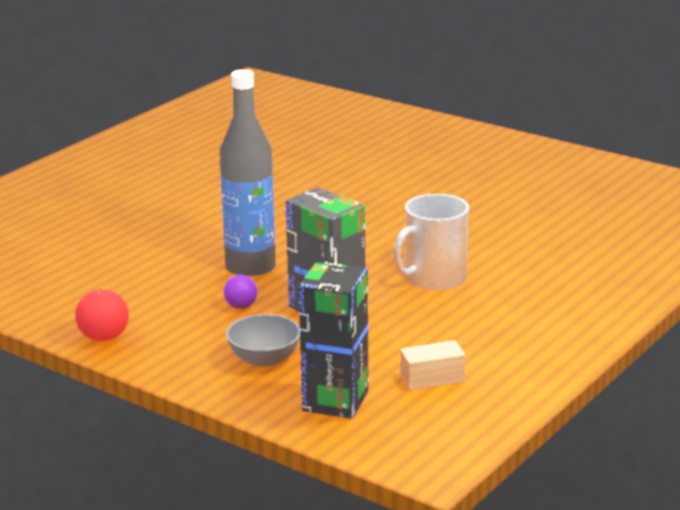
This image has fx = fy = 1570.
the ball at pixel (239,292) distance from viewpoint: 2.18 meters
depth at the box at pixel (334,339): 1.9 meters
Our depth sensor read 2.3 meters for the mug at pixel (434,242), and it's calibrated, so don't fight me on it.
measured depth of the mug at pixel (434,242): 2.3 meters
